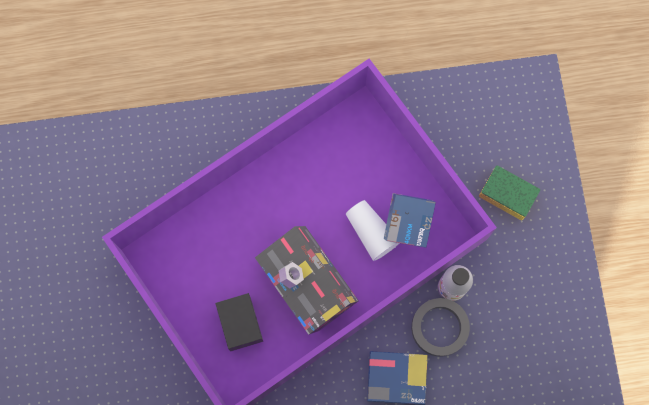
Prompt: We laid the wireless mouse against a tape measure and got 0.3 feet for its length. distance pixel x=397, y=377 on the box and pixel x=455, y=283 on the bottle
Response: 0.7 feet

